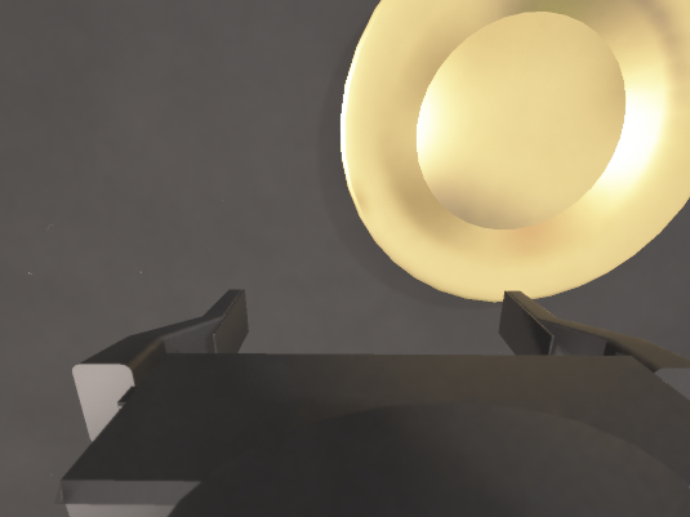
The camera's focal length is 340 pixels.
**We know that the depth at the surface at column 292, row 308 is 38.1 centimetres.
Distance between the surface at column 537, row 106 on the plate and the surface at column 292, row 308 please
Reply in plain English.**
Straight-line distance, the surface at column 537, row 106 on the plate to the surface at column 292, row 308: 30.7 centimetres.

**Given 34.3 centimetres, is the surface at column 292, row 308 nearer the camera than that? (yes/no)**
No

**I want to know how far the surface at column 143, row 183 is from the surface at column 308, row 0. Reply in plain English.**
The vector from the surface at column 143, row 183 to the surface at column 308, row 0 has a length of 22.2 centimetres.

